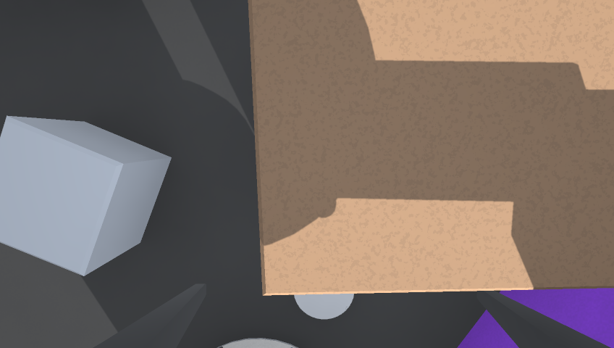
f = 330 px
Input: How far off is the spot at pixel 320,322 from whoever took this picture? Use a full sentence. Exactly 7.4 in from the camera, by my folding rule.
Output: The depth of the spot at pixel 320,322 is 7.4 in.
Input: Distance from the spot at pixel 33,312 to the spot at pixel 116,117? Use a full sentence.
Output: The segment joining the spot at pixel 116,117 and the spot at pixel 33,312 has a length of 4.9 in.
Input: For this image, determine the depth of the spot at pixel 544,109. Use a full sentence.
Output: The spot at pixel 544,109 has a depth from the camera of 2.9 in.
